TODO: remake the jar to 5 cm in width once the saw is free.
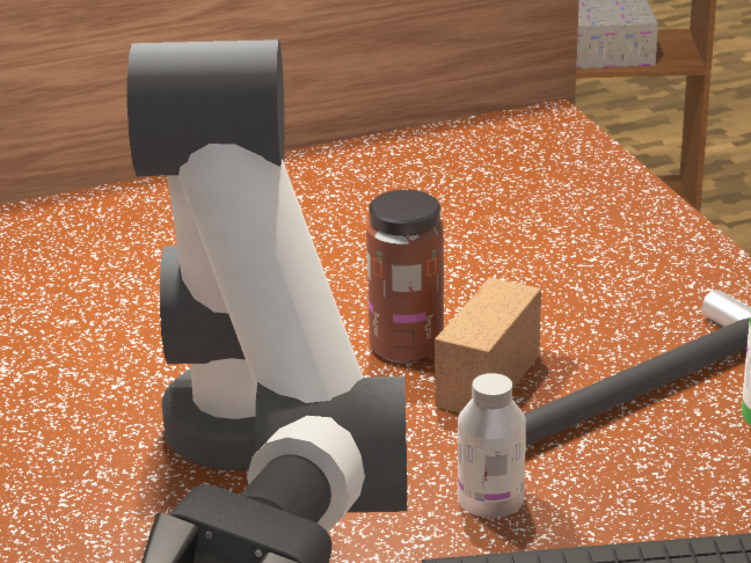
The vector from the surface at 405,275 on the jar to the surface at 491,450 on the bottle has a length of 23 cm.
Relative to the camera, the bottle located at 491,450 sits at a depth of 145 cm.
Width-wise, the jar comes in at 6 cm.
